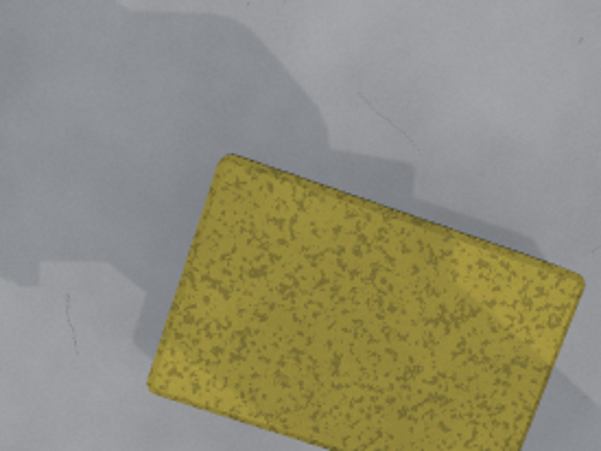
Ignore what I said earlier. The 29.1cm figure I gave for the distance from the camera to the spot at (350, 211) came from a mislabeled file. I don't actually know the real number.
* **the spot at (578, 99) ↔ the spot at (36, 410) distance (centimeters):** 18.2
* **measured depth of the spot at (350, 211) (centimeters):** 23.5
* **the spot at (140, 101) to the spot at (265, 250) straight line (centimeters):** 6
